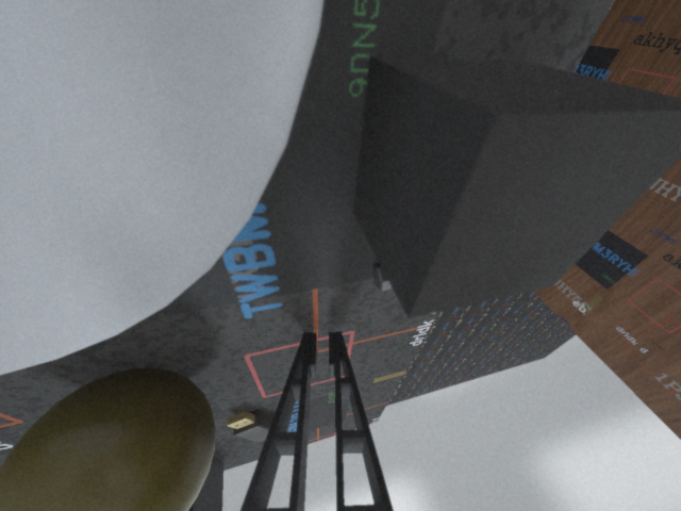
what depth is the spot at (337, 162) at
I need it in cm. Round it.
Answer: 7
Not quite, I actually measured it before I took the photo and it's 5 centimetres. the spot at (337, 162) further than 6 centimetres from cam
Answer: No
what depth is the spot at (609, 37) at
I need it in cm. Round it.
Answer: 24
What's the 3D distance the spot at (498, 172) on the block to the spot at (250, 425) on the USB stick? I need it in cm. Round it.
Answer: 14
